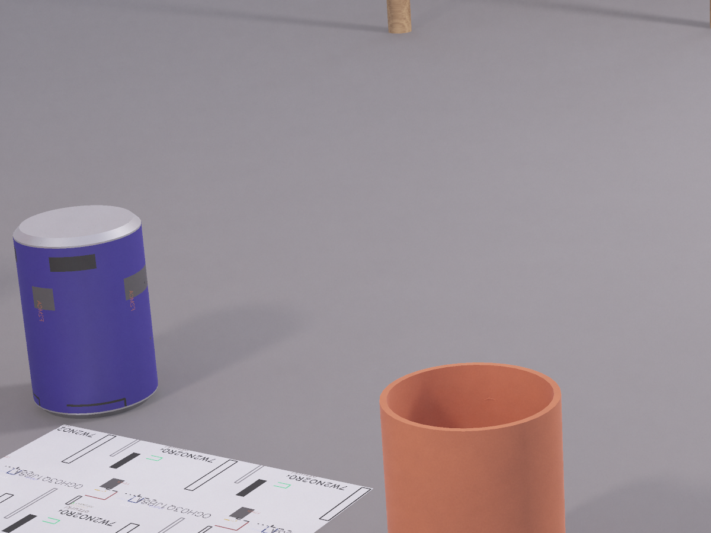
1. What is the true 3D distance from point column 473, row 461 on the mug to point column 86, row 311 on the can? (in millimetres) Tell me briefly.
Around 352 mm.
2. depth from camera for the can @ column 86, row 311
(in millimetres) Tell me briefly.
1018 mm, roughly.
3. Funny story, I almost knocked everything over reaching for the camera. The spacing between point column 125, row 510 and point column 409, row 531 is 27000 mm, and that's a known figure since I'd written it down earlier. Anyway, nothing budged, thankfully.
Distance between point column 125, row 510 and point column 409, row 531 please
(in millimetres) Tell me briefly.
Roughly 213 mm. The 27000 mm figure must have the wrong number or unit.
